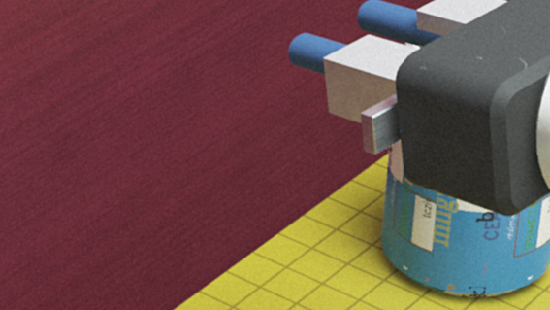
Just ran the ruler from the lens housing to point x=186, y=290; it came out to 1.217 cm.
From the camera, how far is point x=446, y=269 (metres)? 0.946 meters
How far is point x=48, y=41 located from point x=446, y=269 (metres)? 0.226 meters
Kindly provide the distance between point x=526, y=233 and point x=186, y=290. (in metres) 0.322 meters
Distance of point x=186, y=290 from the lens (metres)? About 1.217 meters, going by the photo. Is 1.217 cm a typo?
